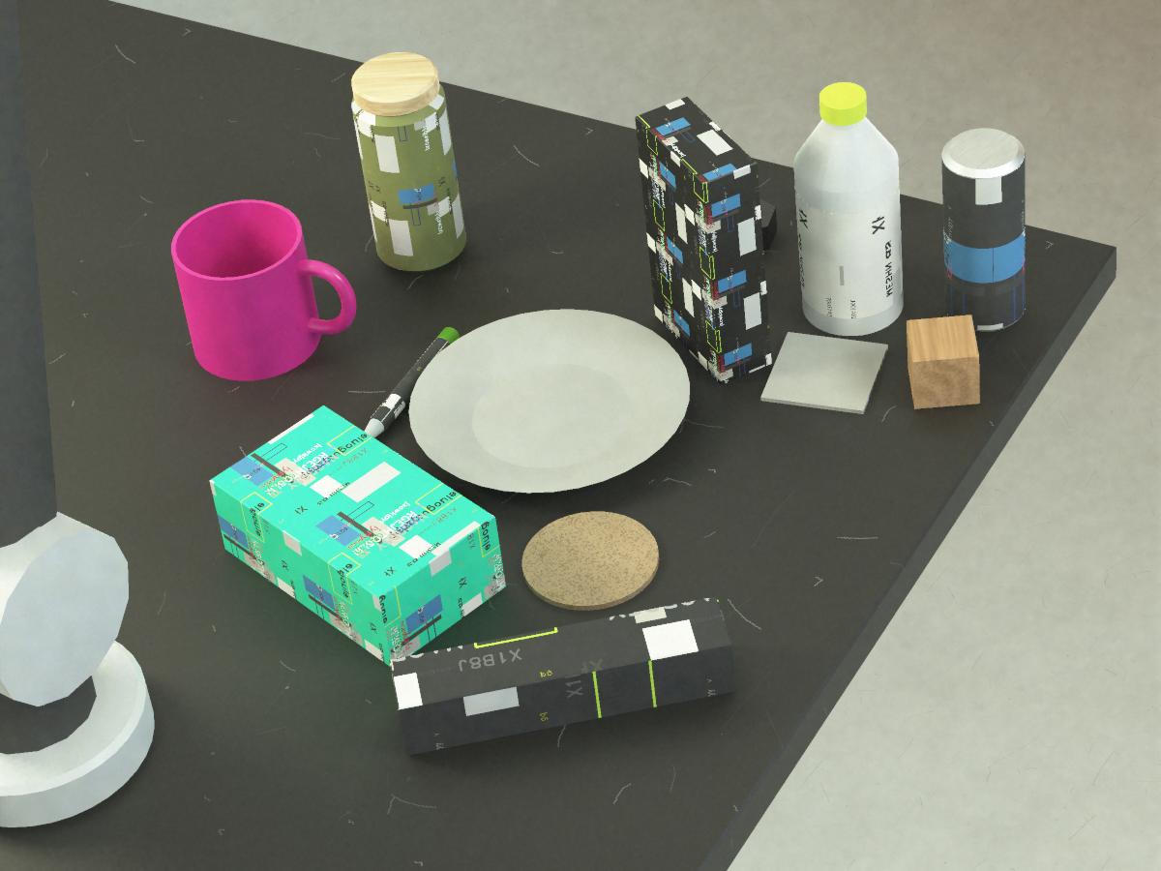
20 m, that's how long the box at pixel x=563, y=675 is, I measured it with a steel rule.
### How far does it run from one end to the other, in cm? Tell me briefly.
I think there's been a mix-up: it looks like 20 cm, not 20 m.

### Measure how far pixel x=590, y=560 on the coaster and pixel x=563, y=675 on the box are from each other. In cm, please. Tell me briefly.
Roughly 14 cm in a straight line.

